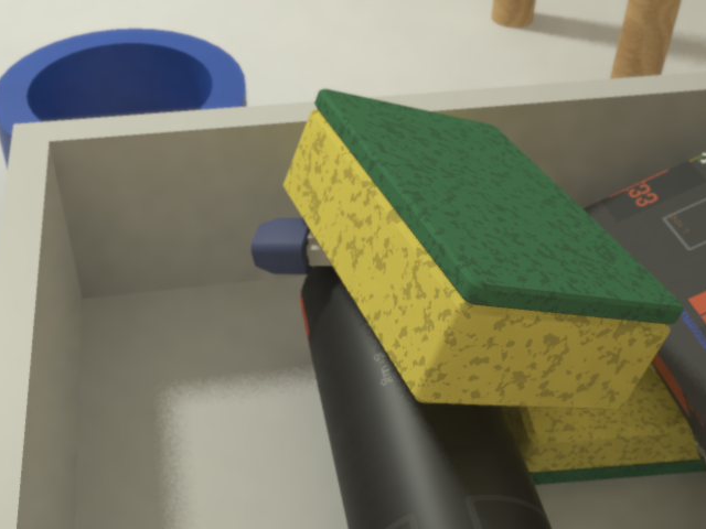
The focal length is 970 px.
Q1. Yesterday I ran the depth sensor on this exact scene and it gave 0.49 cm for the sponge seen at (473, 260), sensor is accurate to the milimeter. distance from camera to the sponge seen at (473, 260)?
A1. Roughly 22.9 cm. The 0.49 cm figure must have the wrong number or unit.

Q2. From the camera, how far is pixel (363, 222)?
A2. 26.5 cm

